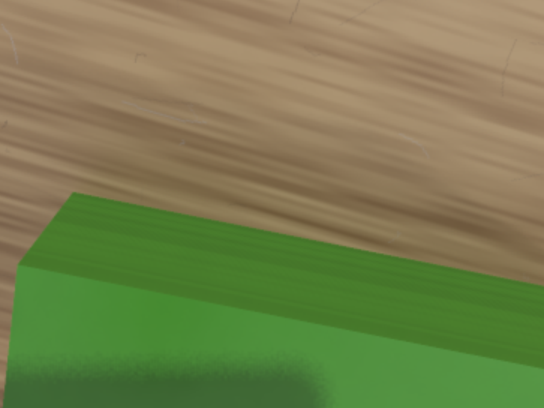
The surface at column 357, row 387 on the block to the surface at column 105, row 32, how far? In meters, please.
about 0.087 m
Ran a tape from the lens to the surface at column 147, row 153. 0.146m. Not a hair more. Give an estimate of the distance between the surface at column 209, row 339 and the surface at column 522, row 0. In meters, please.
about 0.087 m
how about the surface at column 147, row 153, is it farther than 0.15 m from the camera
no
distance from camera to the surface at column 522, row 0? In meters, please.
about 0.14 m
